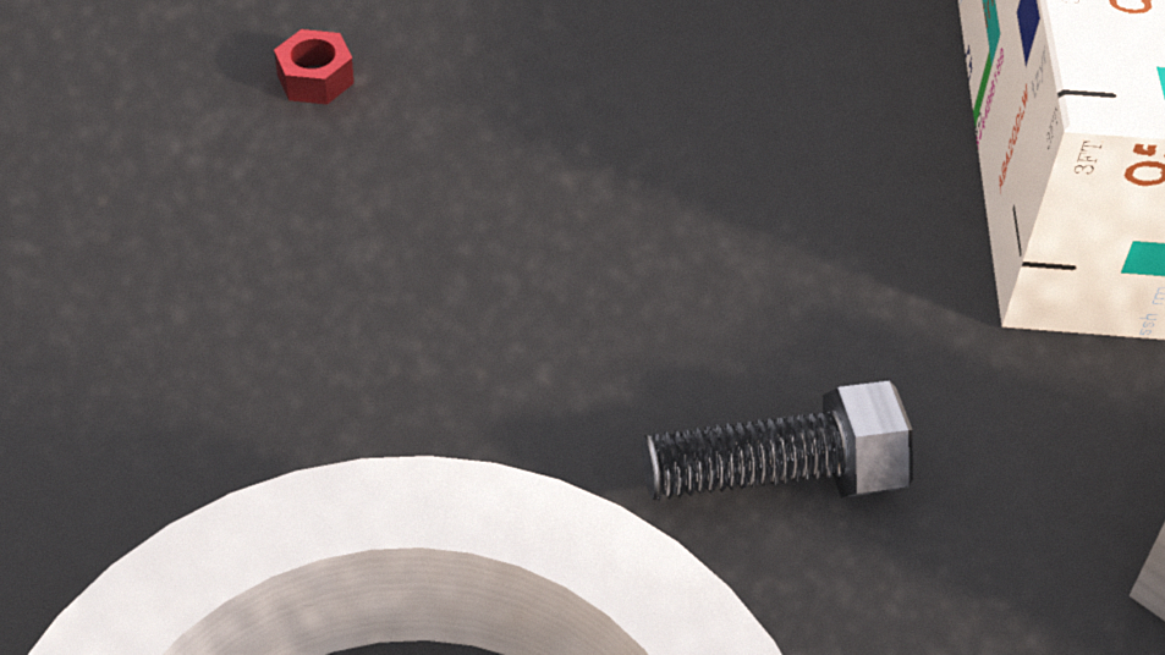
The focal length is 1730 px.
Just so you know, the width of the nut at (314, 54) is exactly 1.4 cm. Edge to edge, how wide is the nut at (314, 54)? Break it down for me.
Physical size: about 1.4 cm (as stated)
There's nothing to calculate: the width is 1.4 cm.
